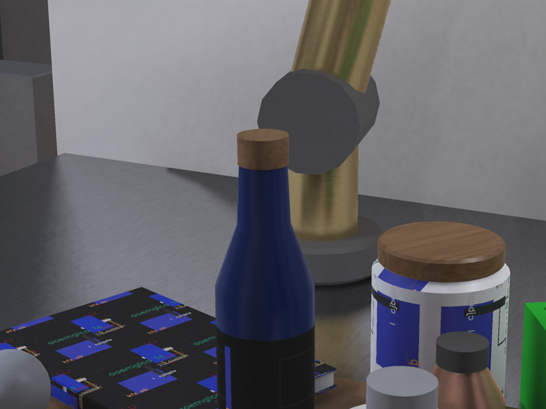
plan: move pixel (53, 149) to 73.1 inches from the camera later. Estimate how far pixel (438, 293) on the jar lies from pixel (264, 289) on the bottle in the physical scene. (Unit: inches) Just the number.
4.7
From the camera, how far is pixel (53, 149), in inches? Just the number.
99.3
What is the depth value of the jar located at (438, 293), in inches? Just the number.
30.4
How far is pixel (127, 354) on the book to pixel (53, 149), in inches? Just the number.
63.6
